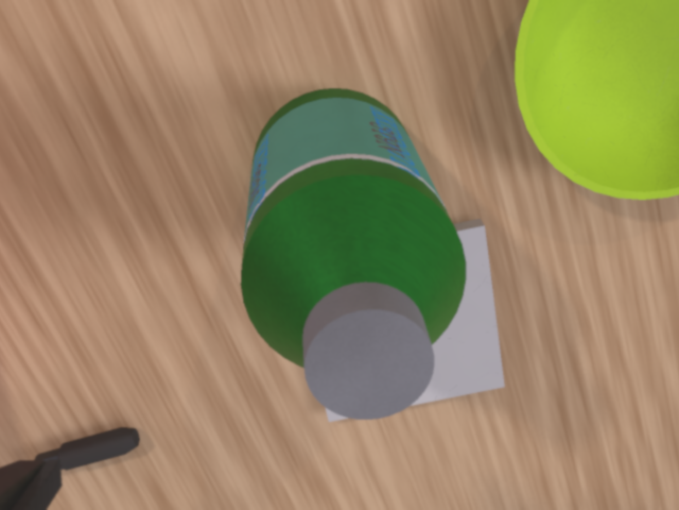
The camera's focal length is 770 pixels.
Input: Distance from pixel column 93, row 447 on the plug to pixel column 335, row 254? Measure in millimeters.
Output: 200
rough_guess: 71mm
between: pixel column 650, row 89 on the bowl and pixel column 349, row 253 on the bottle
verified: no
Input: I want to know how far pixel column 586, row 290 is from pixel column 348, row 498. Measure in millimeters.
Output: 150
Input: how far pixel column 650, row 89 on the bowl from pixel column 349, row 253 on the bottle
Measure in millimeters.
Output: 166
